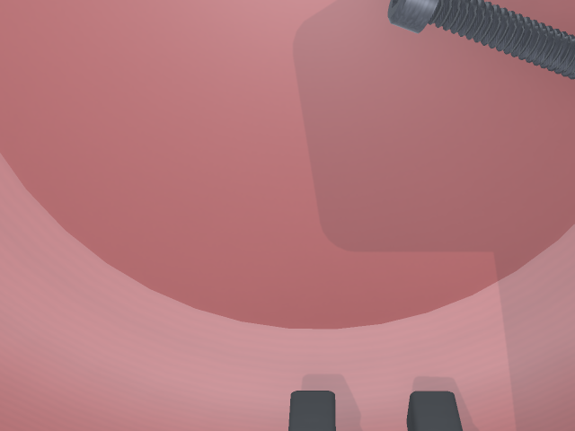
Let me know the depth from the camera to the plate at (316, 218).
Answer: About 10.4cm.
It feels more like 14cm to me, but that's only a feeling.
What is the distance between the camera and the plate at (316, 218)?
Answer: It's about 10.4cm away.
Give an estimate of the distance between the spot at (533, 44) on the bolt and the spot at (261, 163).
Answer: Somewhere around 4.8cm.
